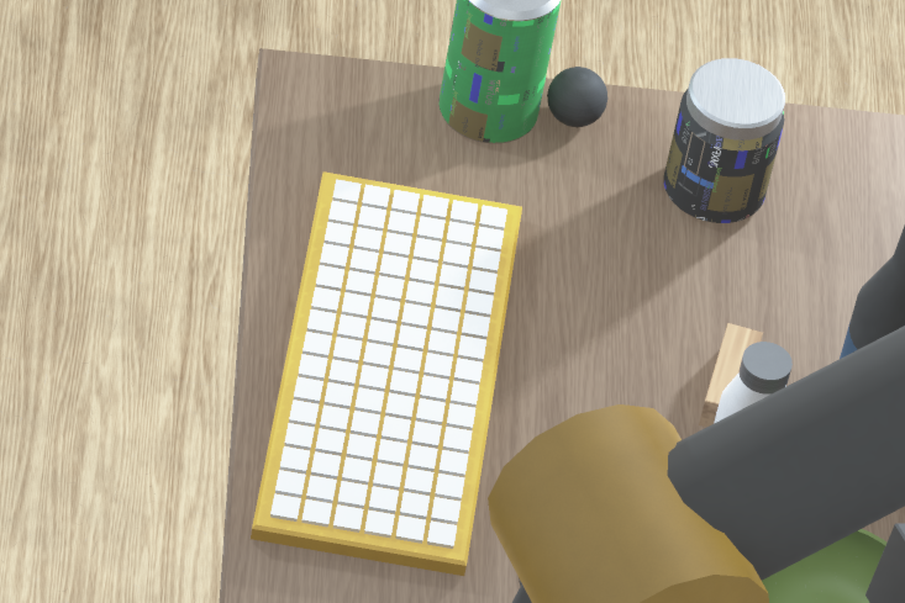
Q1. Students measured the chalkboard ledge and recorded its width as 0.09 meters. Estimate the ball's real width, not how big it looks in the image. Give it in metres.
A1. 0.04 meters

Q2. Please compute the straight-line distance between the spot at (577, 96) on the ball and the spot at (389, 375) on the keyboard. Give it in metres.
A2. 0.27 meters

